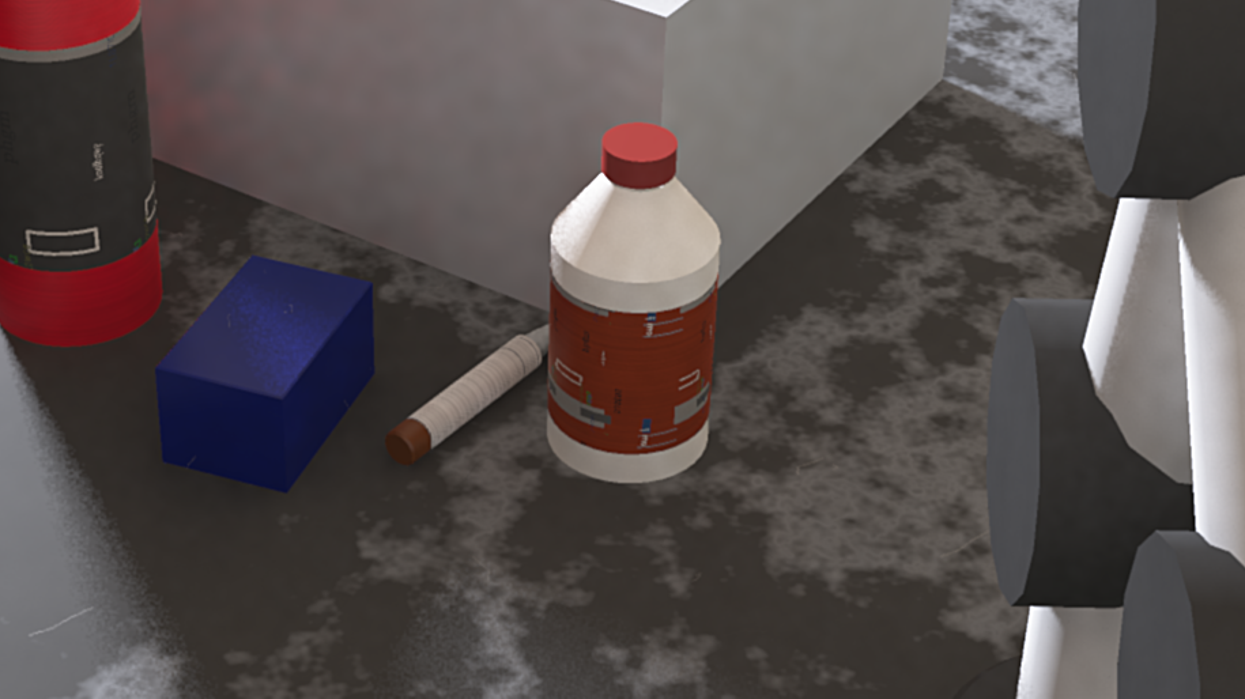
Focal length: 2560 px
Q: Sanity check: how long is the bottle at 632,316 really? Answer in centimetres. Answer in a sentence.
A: The true length of the bottle at 632,316, not its pixel size, is 15.4 cm.
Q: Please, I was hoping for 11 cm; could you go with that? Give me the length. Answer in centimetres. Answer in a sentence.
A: The longest visible dimension of the bottle at 632,316 is 15.4 cm.
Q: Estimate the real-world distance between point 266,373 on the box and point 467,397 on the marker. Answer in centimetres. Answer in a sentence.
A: Between point 266,373 on the box and point 467,397 on the marker, the distance is 9.4 cm.
